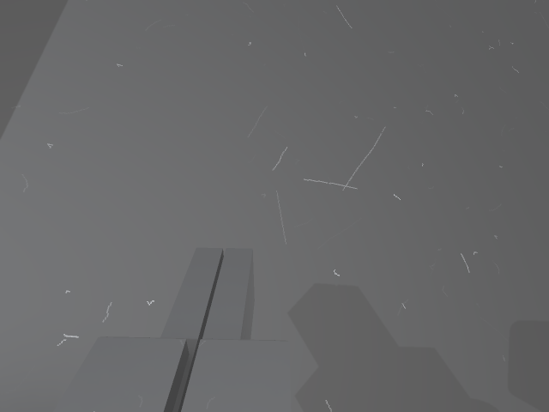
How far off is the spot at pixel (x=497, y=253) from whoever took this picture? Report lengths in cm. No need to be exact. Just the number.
21
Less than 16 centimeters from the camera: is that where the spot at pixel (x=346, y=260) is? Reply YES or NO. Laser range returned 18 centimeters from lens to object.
NO
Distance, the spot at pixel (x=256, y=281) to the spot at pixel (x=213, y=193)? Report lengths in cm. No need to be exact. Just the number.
5
